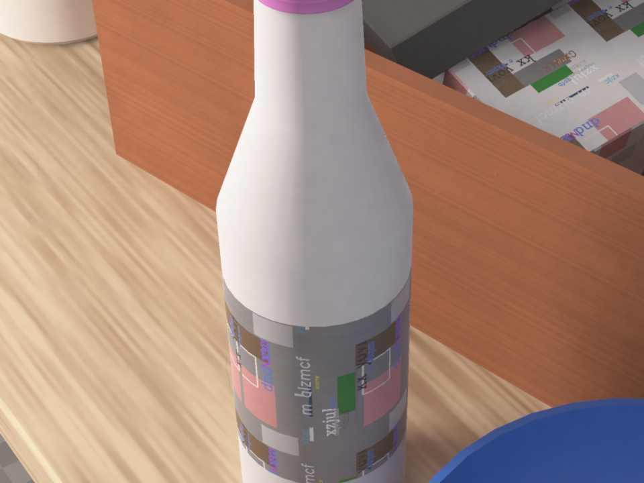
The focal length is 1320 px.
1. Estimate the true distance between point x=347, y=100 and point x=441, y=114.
4.7 inches.
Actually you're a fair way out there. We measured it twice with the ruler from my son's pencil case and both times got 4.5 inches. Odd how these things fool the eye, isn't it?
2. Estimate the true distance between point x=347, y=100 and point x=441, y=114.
4.5 inches.
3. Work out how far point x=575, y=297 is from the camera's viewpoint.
18.1 inches.
